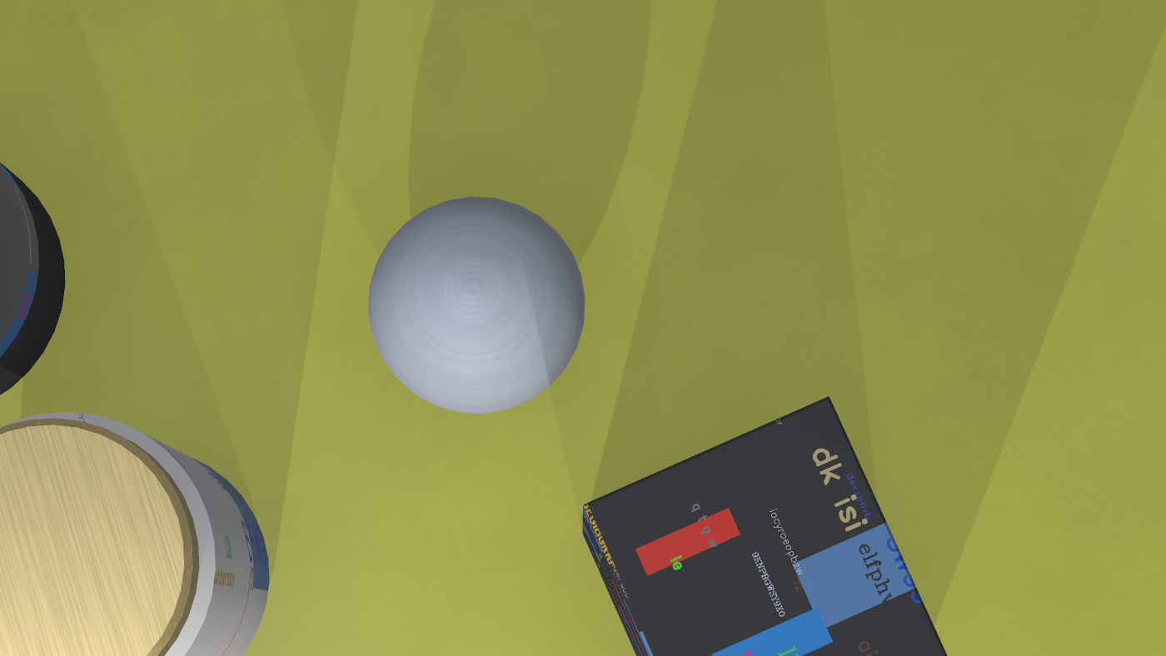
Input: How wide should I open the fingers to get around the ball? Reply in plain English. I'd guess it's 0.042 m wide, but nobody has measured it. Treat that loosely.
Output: The ball: about 0.065 m.
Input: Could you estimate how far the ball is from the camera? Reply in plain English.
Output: That's 0.742 m.
